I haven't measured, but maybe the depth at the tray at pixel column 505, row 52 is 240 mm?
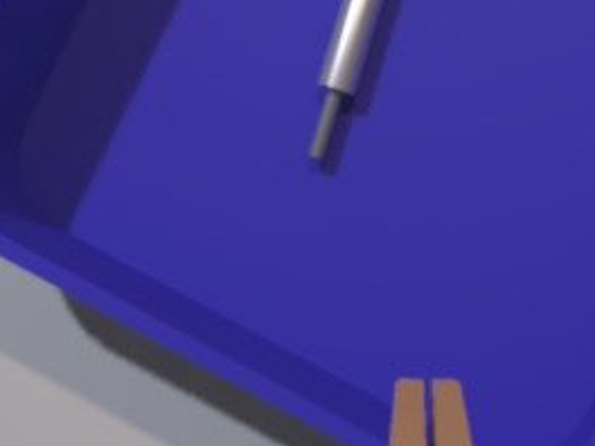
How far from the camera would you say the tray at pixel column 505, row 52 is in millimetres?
Estimated at 279 mm.

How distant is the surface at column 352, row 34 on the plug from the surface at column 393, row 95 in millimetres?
19 mm or so.

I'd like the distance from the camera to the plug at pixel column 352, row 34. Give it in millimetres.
278 mm from the camera.

